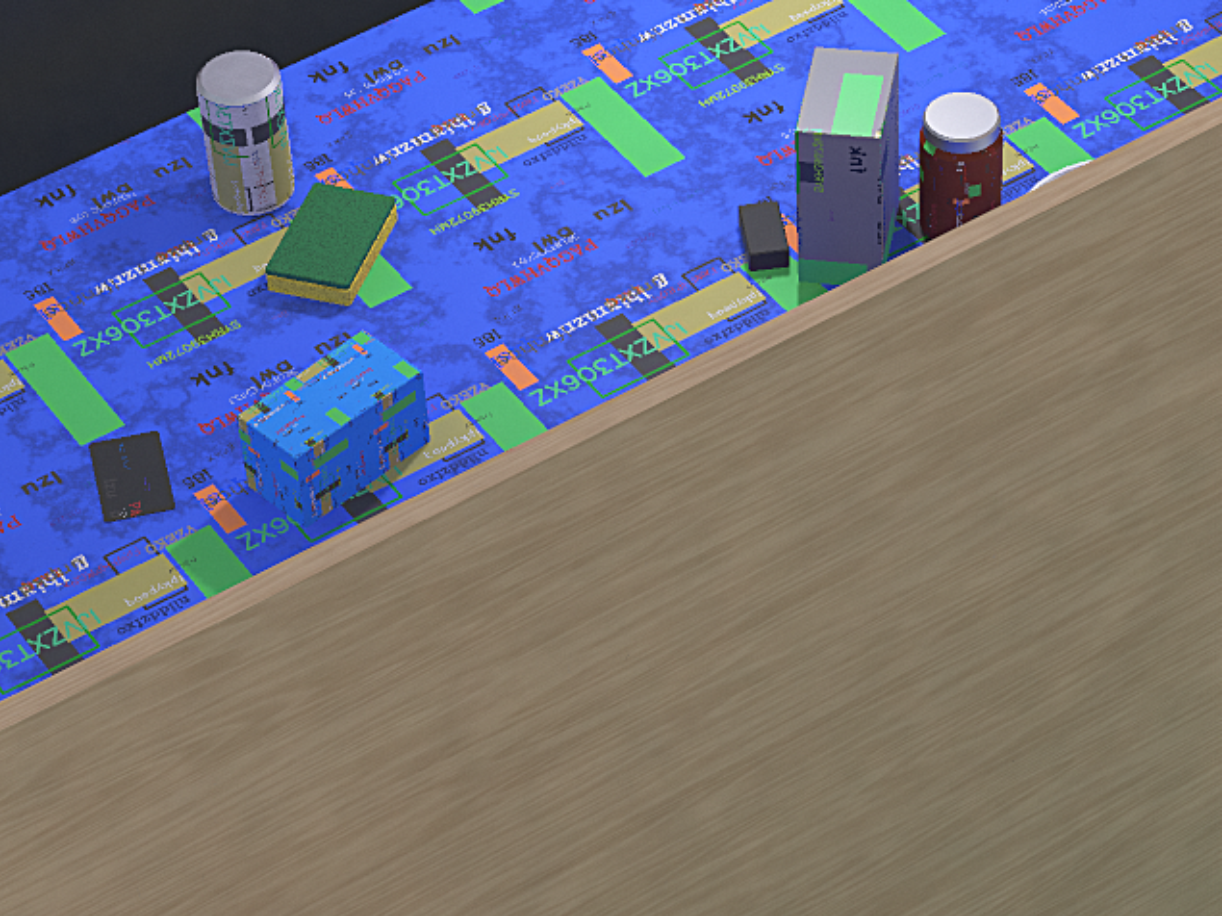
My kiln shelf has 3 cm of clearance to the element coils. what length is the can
The true length of the can, not its pixel size, is 13 cm.

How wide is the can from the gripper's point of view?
The width across the can works out to 6 cm.

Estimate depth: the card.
In camera coordinates, the card has a depth of 317 cm.

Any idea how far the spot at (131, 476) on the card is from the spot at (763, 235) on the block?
Taking depth into account, the spot at (131, 476) on the card and the spot at (763, 235) on the block are 53 cm apart.

